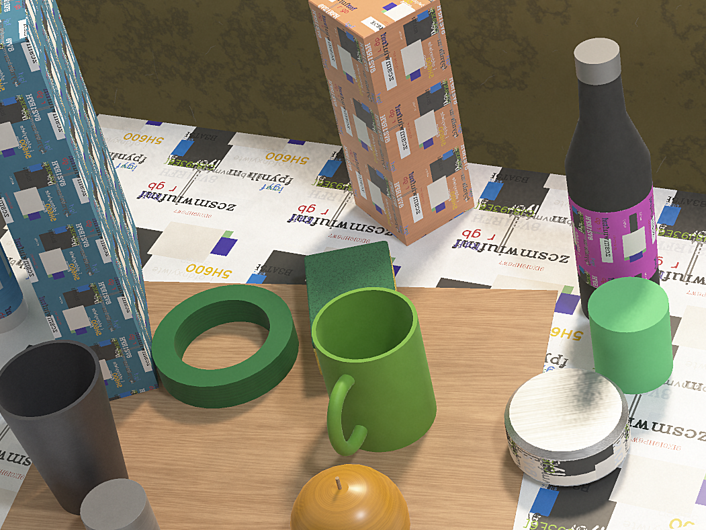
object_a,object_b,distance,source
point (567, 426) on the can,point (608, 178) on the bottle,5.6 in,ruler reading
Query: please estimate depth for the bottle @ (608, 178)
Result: around 35.9 in
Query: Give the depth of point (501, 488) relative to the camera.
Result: around 35.8 in
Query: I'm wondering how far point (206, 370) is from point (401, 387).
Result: around 5.6 in
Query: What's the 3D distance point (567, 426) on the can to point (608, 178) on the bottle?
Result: 5.6 in
